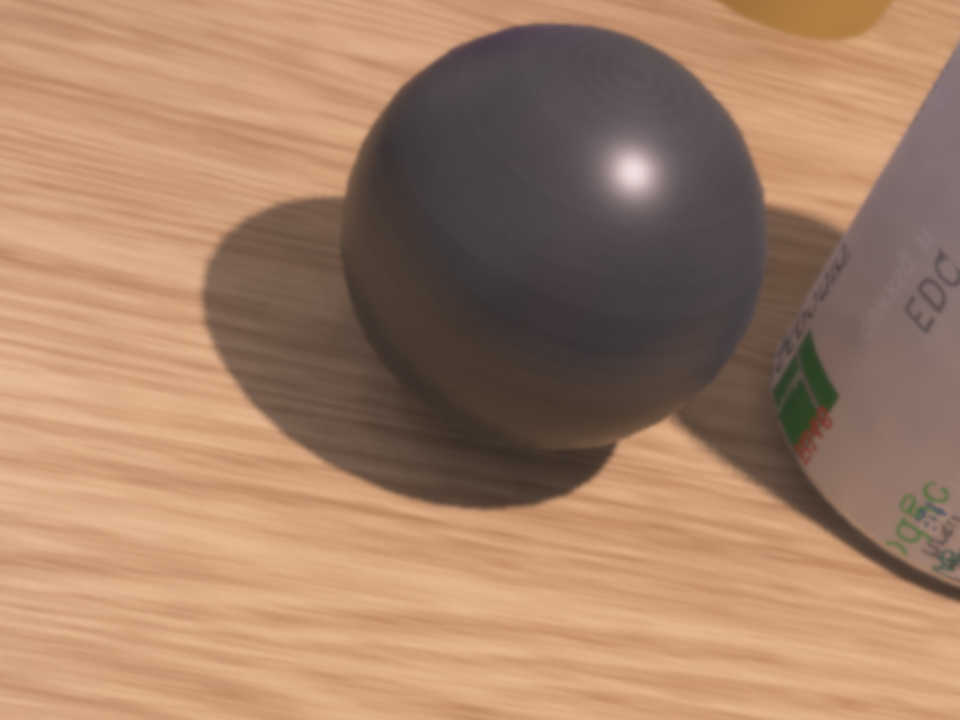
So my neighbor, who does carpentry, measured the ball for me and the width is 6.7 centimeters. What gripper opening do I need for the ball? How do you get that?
Physical size = 6.7 cm (given)
There's nothing to calculate: the width is 6.7 cm.
